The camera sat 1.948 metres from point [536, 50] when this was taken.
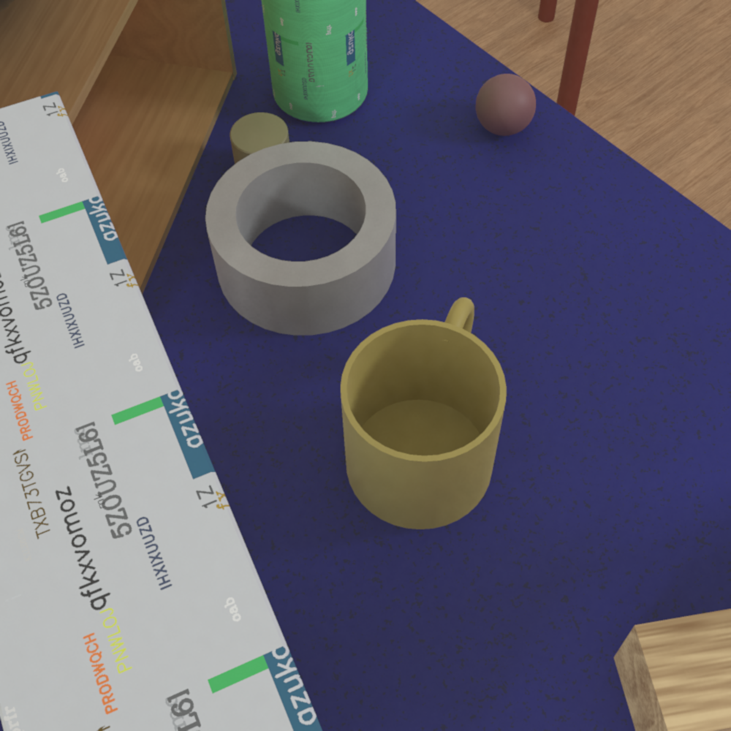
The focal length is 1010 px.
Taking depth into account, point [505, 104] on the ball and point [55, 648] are 0.61 metres apart.
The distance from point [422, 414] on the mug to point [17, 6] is 0.357 metres.
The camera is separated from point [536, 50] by 1.948 metres.
